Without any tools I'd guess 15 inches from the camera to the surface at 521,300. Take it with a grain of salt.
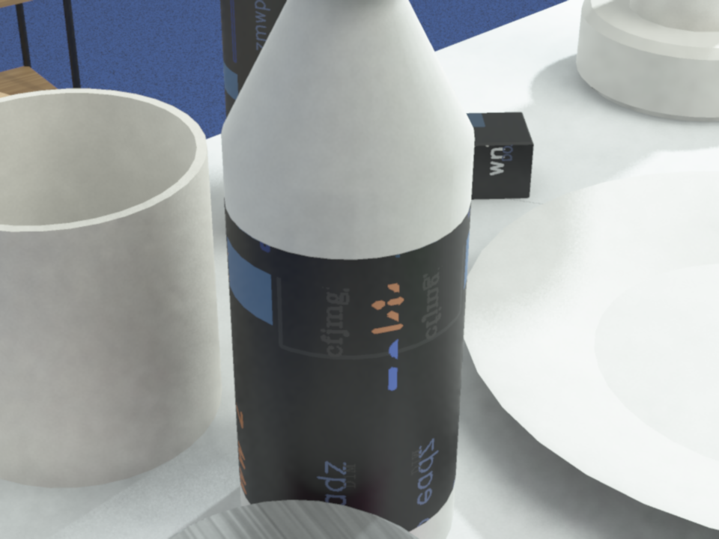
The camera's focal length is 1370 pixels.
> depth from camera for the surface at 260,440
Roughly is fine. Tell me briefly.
It's about 14 inches away.
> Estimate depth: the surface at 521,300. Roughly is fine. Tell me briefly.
Looks like 18 inches.
